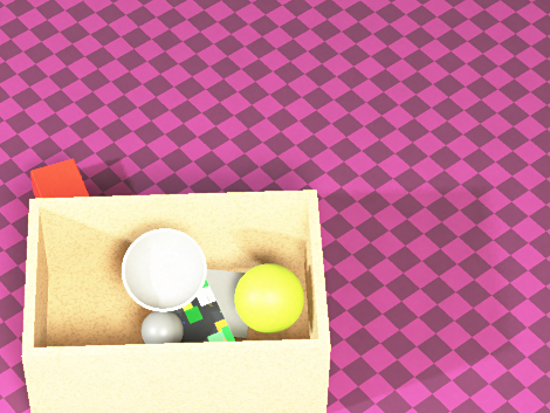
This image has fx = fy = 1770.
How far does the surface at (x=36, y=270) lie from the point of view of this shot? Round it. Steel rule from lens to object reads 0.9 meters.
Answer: 0.9 meters
